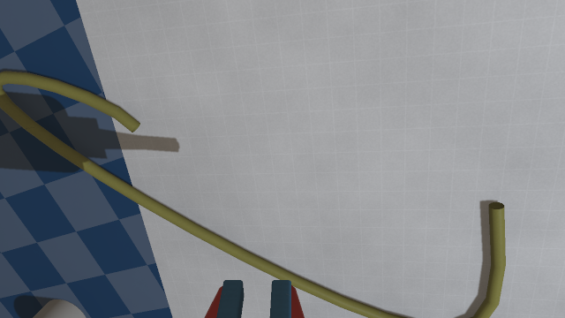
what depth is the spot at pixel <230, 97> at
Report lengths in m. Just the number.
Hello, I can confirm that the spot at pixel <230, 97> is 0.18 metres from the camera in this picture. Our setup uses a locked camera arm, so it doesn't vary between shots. 0.18
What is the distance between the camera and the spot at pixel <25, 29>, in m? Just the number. 0.186
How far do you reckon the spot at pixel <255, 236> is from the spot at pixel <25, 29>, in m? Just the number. 0.154
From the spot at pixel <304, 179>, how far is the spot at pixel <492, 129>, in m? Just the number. 0.086
